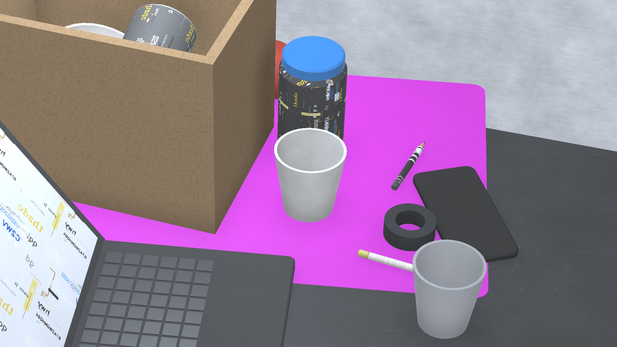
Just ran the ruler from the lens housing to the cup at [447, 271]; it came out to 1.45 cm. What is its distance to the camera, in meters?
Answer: It looks closer to 1.45 metres, so I'd double-check that 1.45 cm.
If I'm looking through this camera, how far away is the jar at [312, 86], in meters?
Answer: 1.57 metres
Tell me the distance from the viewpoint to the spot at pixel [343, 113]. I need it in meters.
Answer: 1.62 metres
